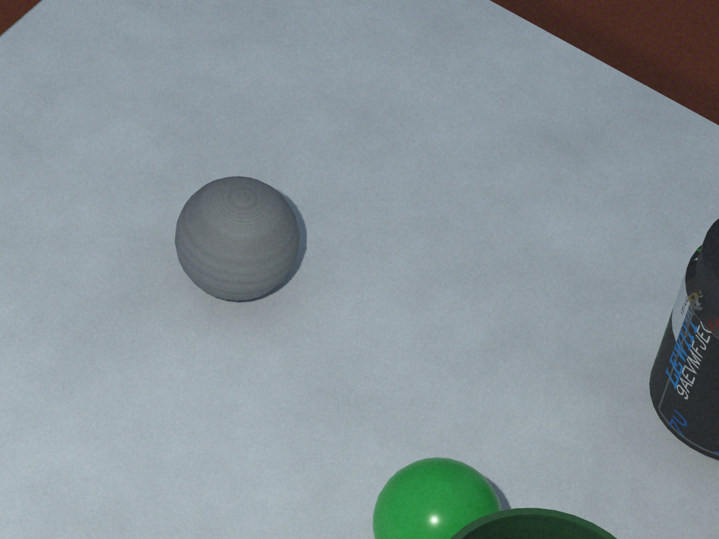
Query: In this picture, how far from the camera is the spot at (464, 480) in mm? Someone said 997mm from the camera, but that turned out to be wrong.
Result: Approx. 1029mm.
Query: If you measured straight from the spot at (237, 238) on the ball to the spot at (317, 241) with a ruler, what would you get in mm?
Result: Approx. 73mm.
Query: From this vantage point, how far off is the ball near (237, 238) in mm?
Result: Approx. 1099mm.
